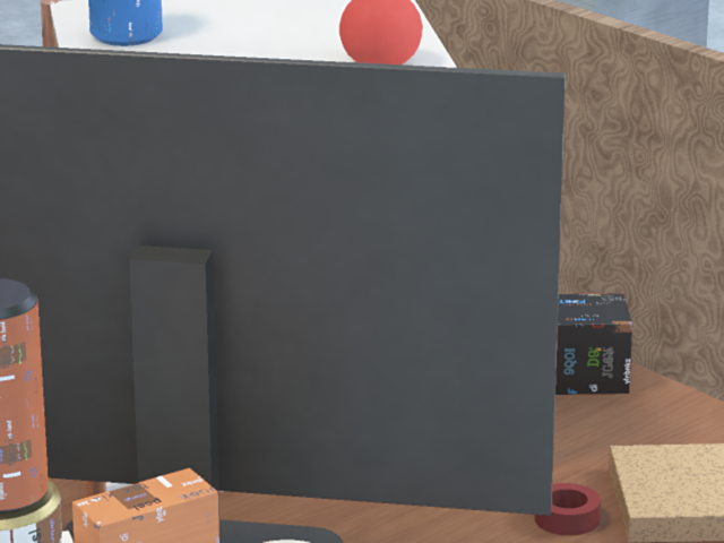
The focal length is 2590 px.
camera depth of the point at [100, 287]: 1.9 m
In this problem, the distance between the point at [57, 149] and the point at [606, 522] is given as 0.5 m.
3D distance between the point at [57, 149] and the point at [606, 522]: 0.5 m
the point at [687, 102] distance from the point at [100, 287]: 0.8 m
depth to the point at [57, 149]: 1.7 m
